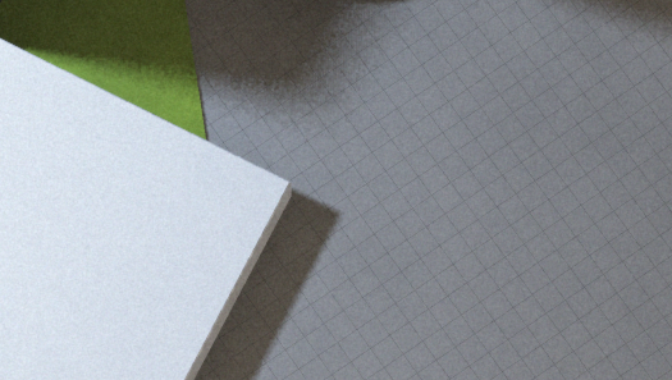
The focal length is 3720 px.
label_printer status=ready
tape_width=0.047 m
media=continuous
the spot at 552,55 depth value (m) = 1.95
